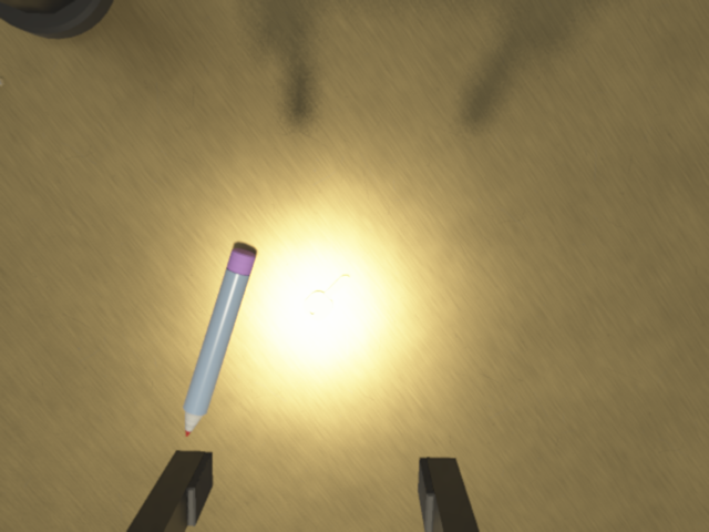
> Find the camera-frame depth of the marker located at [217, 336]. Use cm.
43.4
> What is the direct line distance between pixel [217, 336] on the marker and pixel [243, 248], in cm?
6.5
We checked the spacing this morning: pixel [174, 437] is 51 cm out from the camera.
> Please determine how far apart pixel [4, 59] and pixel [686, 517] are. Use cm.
65.9
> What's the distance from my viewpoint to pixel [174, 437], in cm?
51
